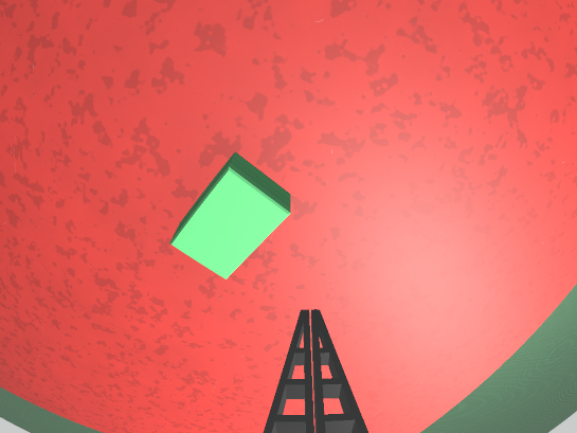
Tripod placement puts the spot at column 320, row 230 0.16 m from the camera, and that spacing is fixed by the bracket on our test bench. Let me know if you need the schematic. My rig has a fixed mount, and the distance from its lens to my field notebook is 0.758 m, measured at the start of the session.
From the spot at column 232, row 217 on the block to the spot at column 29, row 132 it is 0.119 m.
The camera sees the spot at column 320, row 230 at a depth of 0.16 m.
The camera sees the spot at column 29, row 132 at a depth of 0.131 m.
